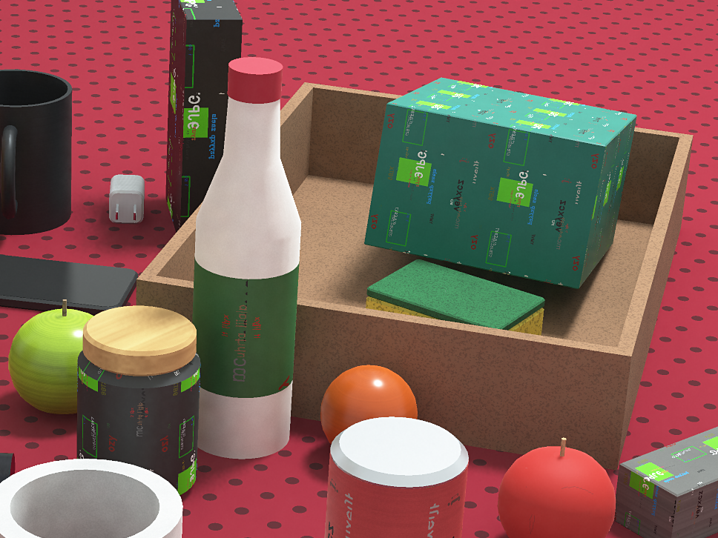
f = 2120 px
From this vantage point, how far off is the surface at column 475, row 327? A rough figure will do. Around 125cm.
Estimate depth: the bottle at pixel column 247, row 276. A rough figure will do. Around 119cm.
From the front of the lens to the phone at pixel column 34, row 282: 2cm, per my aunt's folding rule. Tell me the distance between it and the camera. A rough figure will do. Roughly 143cm. The 2cm figure must have the wrong number or unit.
